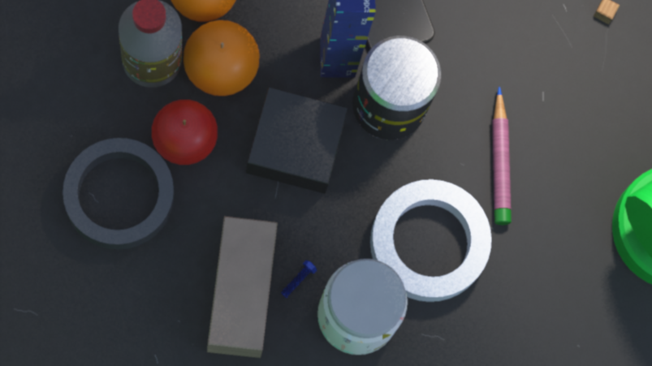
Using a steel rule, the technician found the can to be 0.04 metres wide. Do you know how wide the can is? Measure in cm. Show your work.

Real size ≈ 4.0 cm (given)
So the width is 4.0 cm.
